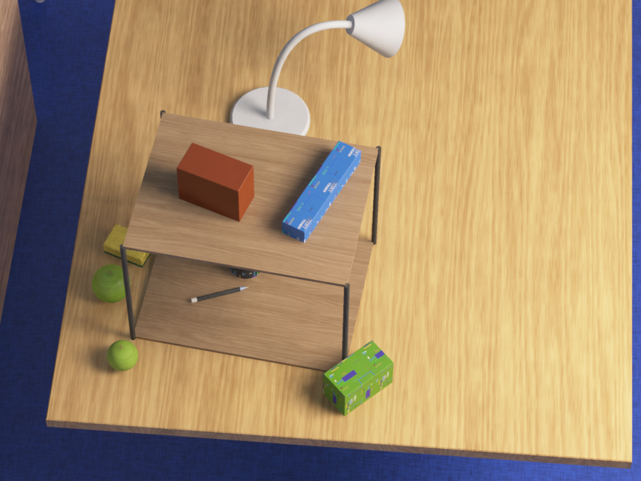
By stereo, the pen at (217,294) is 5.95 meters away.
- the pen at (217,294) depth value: 5.95 meters
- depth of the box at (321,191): 5.57 meters
